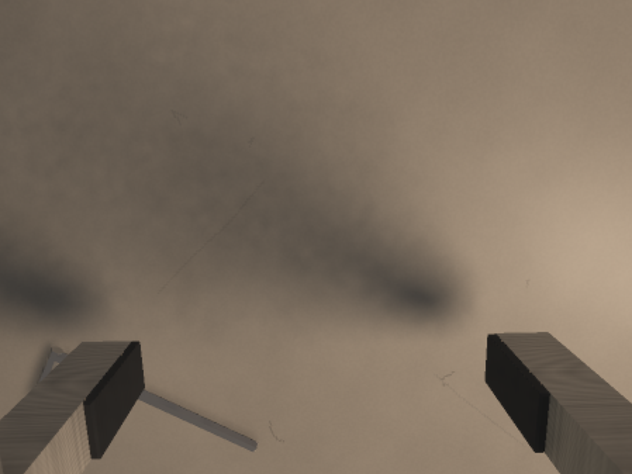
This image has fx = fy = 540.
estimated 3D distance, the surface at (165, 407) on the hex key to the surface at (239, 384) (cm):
2.3
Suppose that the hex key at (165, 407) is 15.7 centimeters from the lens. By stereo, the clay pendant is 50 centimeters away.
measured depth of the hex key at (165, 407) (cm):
15.7
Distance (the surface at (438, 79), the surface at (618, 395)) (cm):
8.4
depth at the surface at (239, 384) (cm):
15.9
